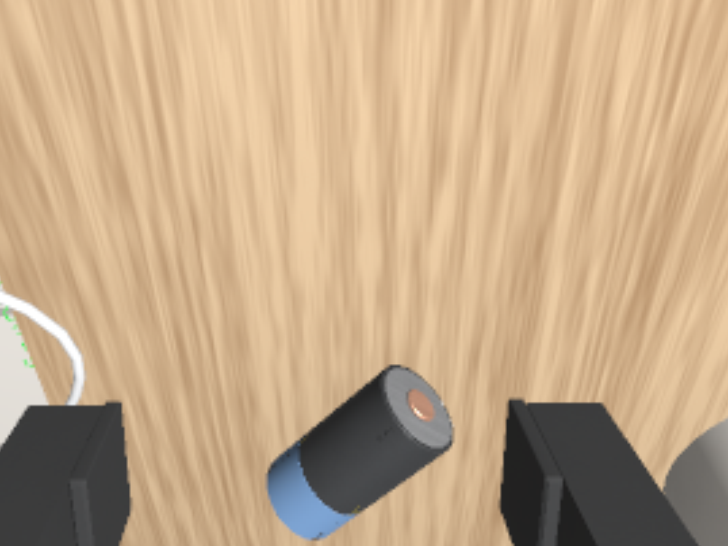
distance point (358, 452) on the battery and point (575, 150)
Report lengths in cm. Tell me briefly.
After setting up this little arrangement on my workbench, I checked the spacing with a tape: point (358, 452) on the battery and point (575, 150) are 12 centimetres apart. It comes to 12 cm.
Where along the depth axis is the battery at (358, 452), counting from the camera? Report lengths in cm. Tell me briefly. That's 25.3 cm.
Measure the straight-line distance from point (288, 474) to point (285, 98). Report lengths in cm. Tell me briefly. I get 14.1 cm.
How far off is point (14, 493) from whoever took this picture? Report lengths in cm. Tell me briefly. It's 12.3 cm away.
